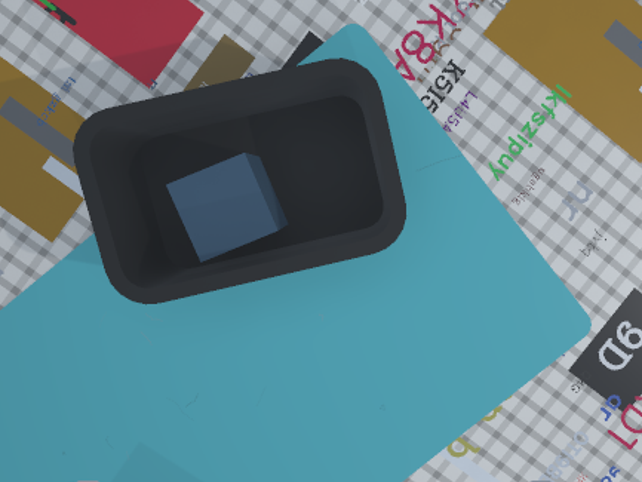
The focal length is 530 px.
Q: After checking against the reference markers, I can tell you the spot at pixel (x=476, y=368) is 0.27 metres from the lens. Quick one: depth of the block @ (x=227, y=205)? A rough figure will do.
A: 0.23 metres
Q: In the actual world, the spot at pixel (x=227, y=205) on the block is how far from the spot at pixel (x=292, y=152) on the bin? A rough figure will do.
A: 0.05 metres
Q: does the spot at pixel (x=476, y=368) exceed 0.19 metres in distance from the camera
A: yes
